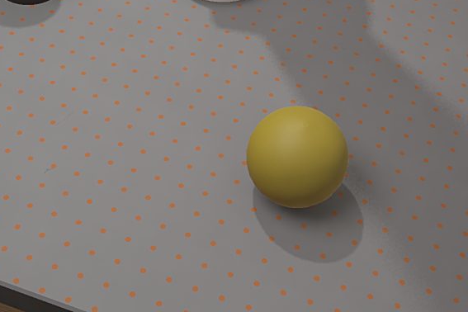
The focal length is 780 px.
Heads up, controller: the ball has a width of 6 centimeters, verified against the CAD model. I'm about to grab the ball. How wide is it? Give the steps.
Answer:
Physical size ~ 6.0 cm (your figure)
Answer: 6.0 cm
